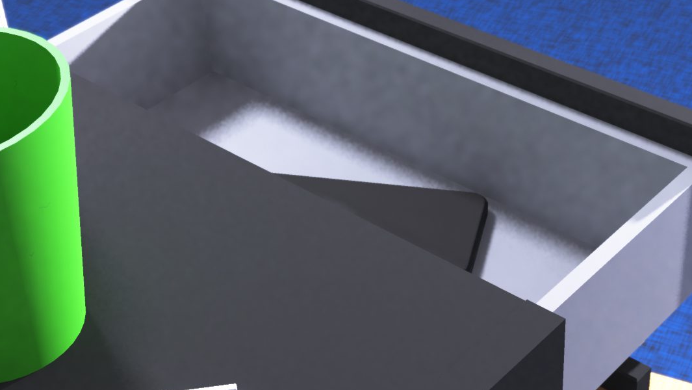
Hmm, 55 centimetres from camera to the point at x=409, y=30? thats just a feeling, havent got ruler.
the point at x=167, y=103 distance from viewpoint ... 79.4 centimetres
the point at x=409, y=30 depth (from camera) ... 69.2 centimetres
